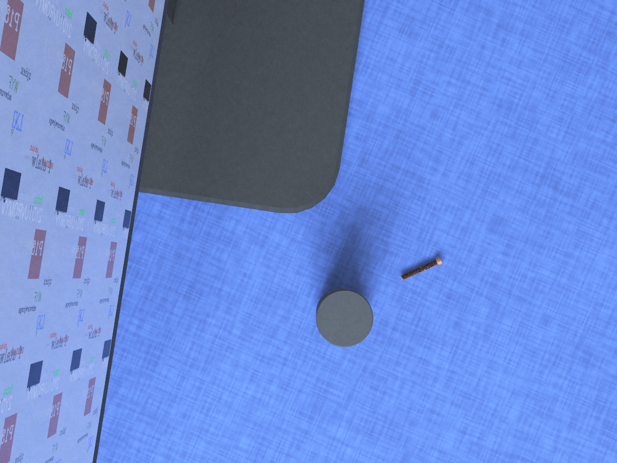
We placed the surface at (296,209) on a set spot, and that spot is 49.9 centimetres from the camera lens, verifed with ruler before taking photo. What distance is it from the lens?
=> 49.9 centimetres
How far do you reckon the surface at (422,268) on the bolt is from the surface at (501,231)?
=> 4.4 centimetres
